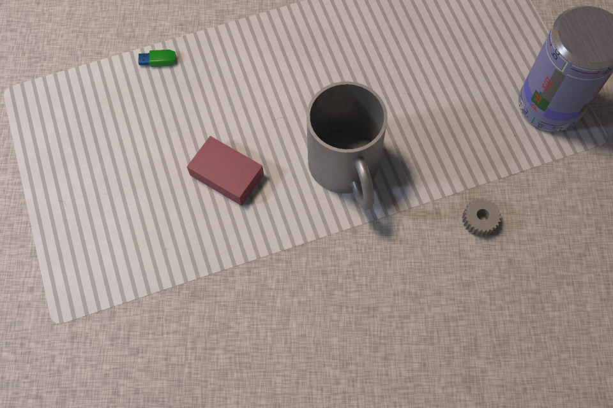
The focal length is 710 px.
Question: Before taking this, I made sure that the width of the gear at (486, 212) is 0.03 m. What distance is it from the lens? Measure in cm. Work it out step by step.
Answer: Physical span = 3.0 cm, as given
Edge pixels: (466, 208), (497, 226)
Span in the image = √((497 − 466)² + (226 − 208)²) = 36 px
Distance from the camera = focal length × physical span / span in the image = 710 × 3.0 / 36 = 59.2 cm
